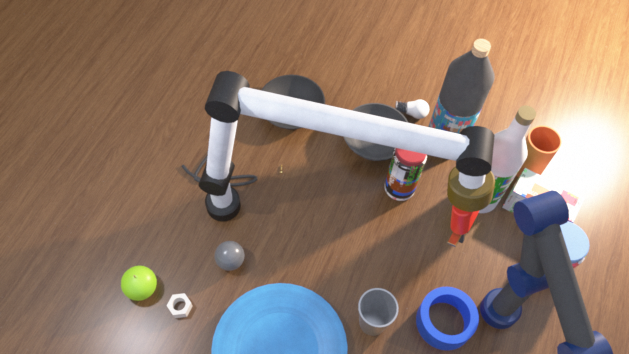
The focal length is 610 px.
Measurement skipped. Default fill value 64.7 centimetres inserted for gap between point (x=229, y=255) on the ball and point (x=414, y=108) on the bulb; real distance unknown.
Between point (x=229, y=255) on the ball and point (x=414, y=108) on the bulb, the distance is 52.4 centimetres.
